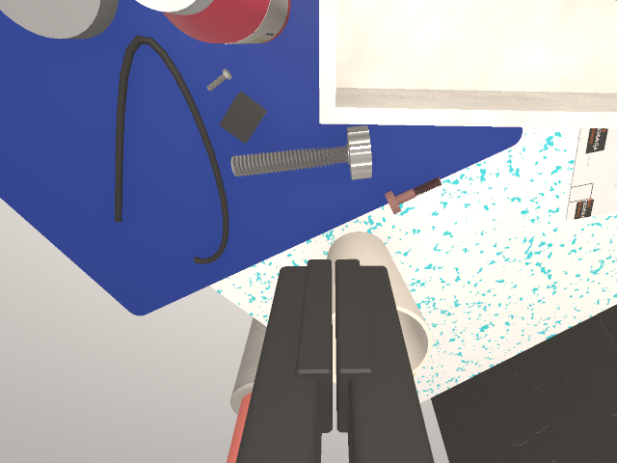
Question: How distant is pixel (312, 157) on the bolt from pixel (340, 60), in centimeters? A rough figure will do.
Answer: 7

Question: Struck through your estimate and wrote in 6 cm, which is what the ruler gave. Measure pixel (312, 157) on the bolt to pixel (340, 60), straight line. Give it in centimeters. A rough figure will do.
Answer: 6

